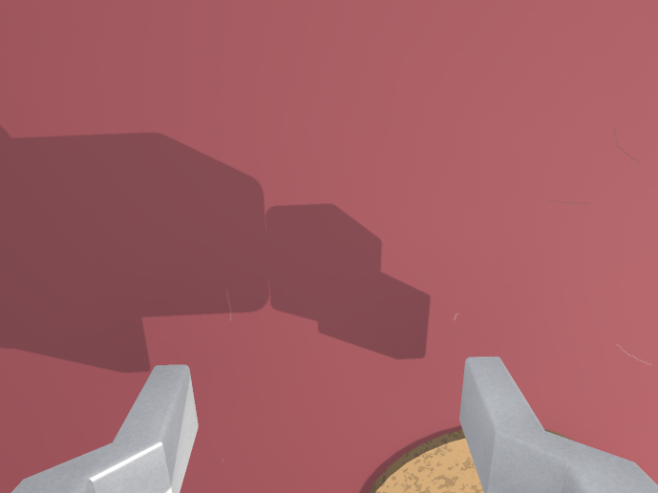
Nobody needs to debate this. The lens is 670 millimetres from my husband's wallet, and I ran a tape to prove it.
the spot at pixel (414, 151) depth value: 143 millimetres
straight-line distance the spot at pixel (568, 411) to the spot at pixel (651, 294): 49 millimetres
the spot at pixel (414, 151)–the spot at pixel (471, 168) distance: 16 millimetres
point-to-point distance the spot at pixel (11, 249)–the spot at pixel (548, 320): 159 millimetres
